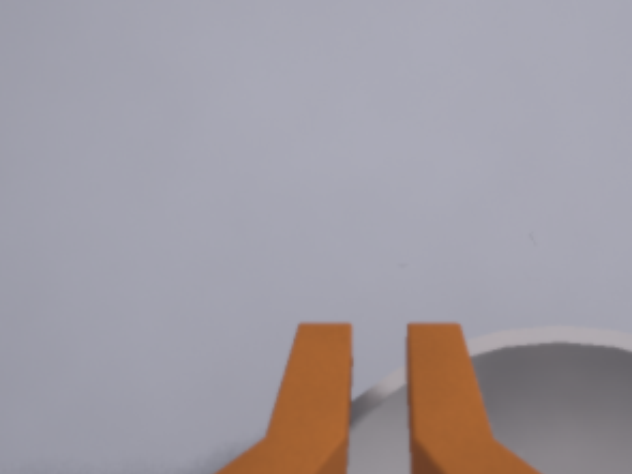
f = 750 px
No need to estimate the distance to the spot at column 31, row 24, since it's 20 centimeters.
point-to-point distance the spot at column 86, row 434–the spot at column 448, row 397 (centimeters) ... 10.6
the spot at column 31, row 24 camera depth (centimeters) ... 20
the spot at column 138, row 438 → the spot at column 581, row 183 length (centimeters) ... 12.9
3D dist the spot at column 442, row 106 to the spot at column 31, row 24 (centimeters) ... 10.8
